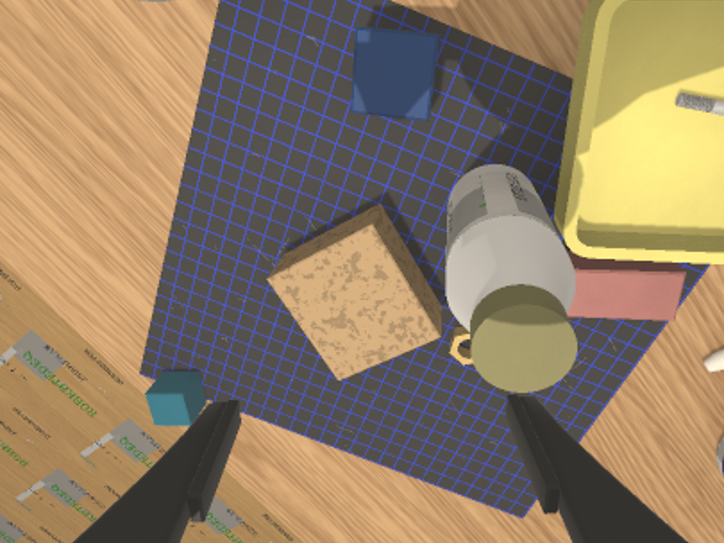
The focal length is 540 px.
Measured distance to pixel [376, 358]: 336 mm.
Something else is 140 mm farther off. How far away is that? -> Going by the figure you gave, it's 476 mm.
